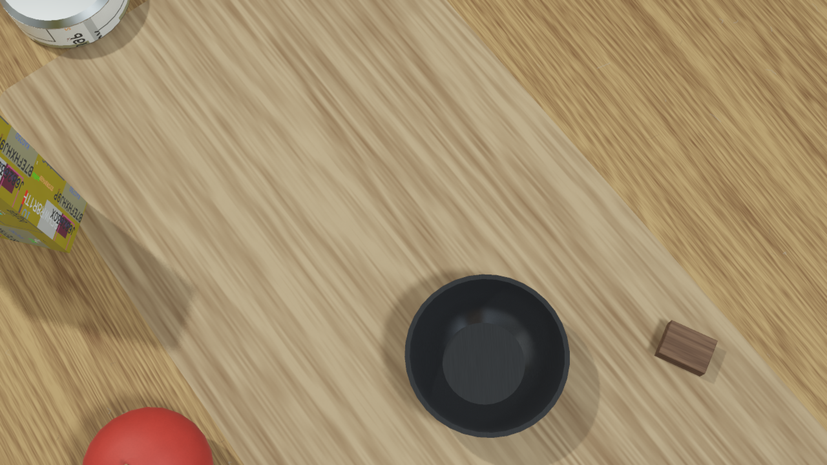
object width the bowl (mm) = 97
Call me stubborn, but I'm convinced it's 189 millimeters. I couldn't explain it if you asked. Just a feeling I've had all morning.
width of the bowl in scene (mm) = 97
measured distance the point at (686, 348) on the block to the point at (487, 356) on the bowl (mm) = 122
